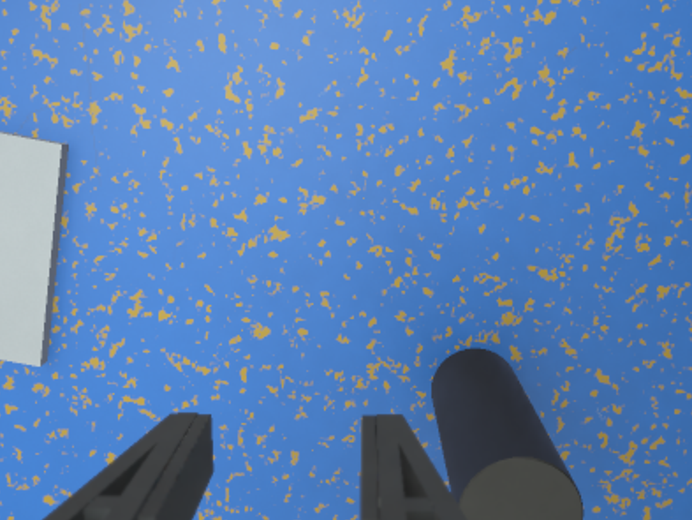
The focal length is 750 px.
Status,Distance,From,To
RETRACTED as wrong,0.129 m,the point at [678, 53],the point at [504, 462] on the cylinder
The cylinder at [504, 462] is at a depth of 0.142 m.
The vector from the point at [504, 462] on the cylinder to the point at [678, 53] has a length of 0.119 m.
